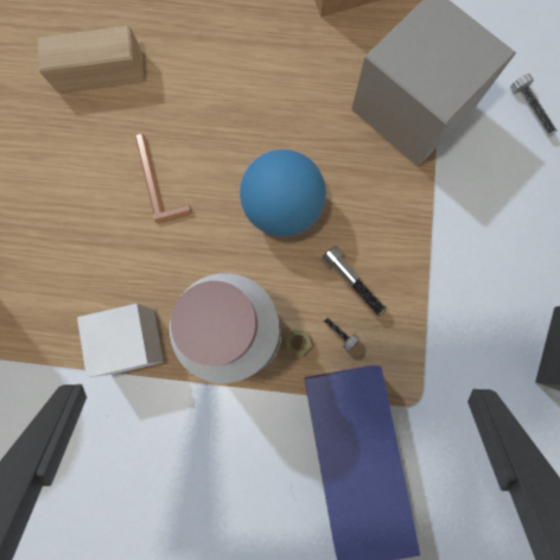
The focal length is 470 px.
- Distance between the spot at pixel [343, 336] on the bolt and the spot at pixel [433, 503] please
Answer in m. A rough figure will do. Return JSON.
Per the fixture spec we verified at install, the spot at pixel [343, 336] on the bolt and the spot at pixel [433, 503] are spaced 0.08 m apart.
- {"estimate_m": 0.08}
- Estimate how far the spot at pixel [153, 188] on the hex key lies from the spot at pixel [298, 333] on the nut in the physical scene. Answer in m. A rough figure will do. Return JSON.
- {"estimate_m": 0.1}
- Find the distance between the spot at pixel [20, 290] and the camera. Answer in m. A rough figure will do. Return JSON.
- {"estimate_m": 0.22}
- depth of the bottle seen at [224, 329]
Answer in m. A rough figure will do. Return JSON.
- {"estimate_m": 0.14}
